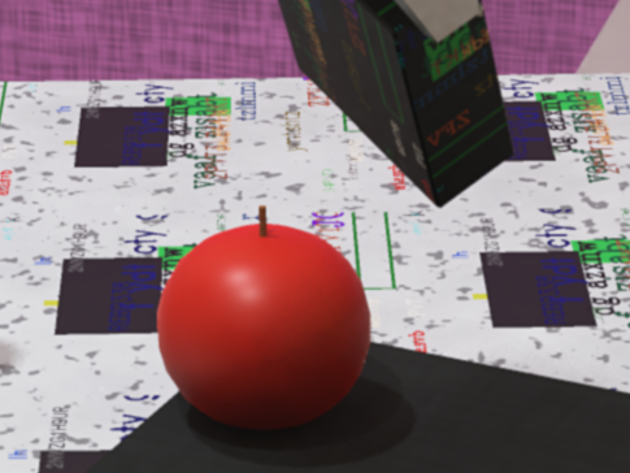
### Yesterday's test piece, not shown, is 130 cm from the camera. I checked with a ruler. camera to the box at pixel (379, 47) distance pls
Approximately 80.2 cm.

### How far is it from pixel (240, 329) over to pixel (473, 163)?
17 cm

